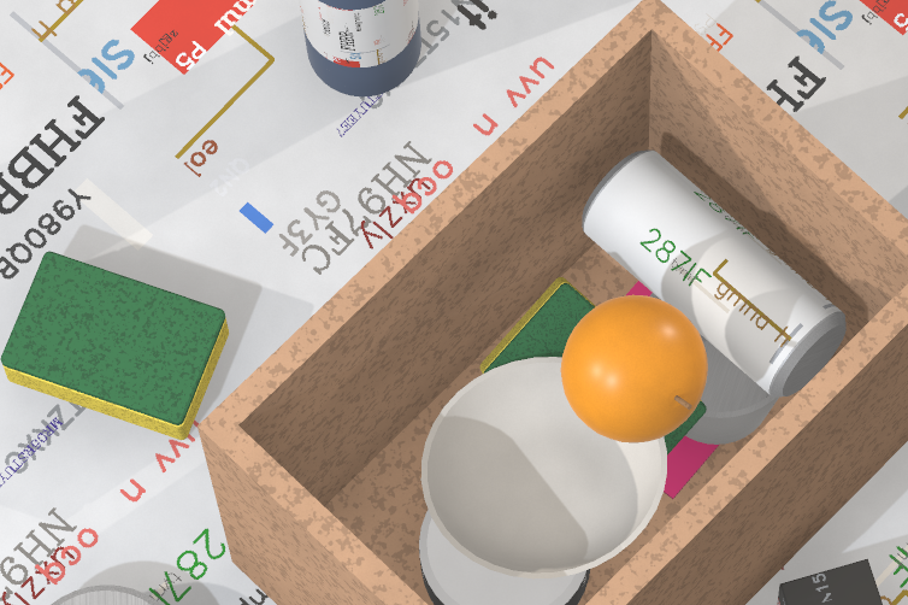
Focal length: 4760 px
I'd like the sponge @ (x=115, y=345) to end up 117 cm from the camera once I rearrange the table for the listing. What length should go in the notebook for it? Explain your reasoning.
Depth ≈ 239.9 cm
Endpoints: (19, 312), (211, 378)
Size in the image = √((211 - 19)² + (378 - 312)²) = 203 px
Real size = depth × size in the image / focal length = 239.9 × 203 / 4760 = 10.2 cm
